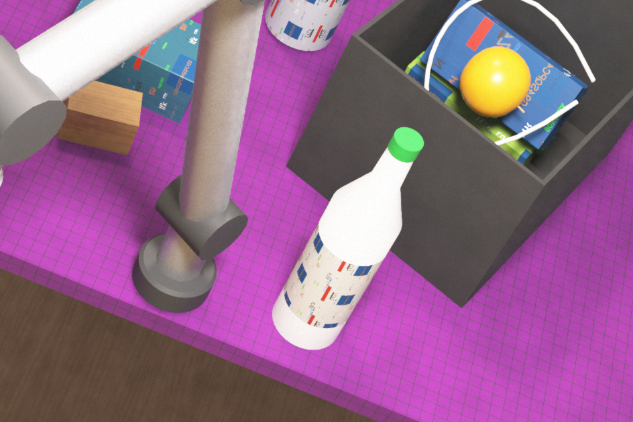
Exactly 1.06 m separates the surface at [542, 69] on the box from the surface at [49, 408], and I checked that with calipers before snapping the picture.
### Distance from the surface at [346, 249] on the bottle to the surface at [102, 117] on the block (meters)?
About 0.33 m.

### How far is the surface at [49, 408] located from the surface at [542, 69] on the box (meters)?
1.06 m.

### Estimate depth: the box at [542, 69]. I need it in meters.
About 1.9 m.

